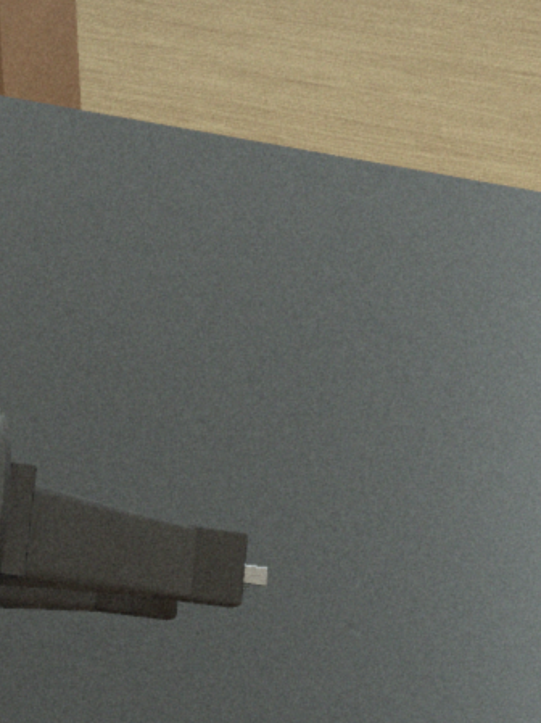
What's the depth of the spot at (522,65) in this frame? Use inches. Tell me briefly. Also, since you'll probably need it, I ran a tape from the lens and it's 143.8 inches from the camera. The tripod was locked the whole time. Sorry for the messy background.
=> That's 143.8 inches.
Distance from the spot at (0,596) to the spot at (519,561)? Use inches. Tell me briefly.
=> Straight line: 10.2 inches.
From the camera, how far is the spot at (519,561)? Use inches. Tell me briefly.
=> The camera is 32.6 inches from the spot at (519,561).
